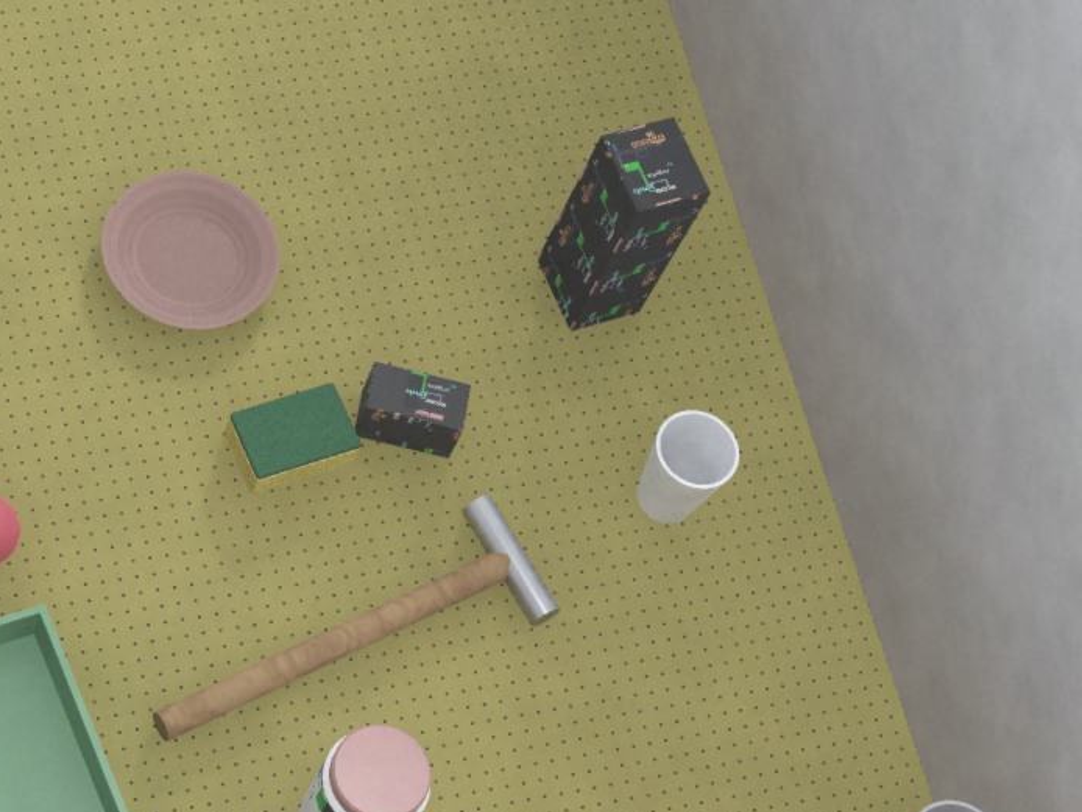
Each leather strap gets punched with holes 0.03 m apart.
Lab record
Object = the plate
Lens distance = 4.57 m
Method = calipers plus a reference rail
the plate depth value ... 4.57 m
